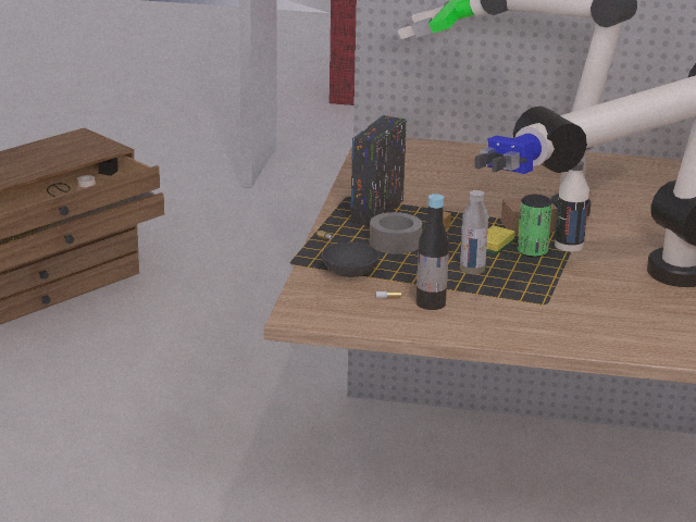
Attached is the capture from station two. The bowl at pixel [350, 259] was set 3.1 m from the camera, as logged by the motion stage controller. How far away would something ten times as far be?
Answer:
31 m
